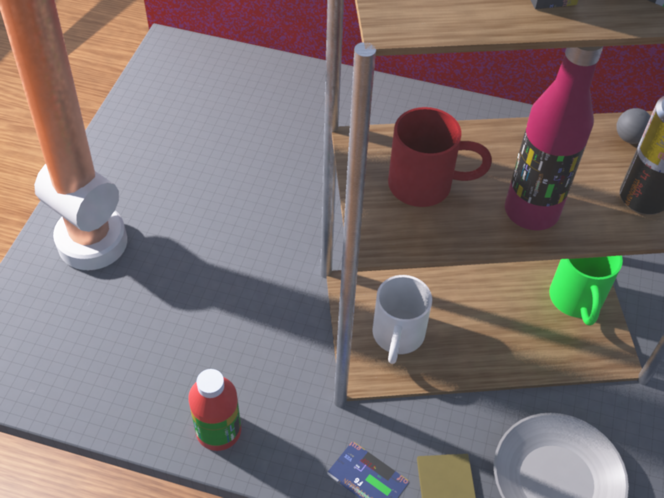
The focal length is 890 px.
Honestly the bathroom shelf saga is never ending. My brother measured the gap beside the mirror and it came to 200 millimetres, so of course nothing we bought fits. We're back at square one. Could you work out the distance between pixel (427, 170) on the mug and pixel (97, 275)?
556 millimetres.

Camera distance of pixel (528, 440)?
1105 millimetres.

